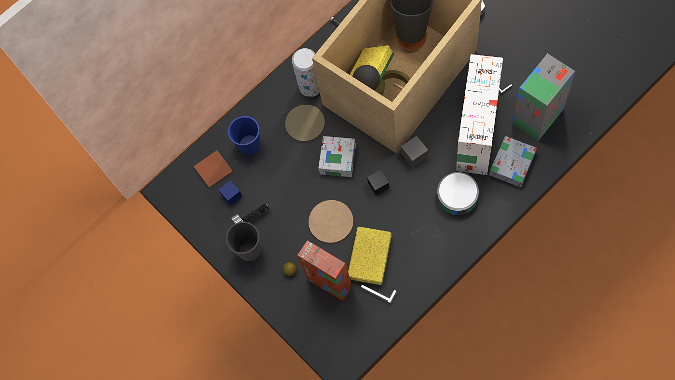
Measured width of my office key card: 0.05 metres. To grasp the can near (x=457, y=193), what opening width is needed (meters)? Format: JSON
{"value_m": 0.08}
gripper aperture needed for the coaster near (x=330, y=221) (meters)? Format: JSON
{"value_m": 0.09}
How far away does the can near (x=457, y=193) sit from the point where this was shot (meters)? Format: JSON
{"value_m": 2.08}
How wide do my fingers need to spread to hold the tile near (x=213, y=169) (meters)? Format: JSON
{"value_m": 0.06}
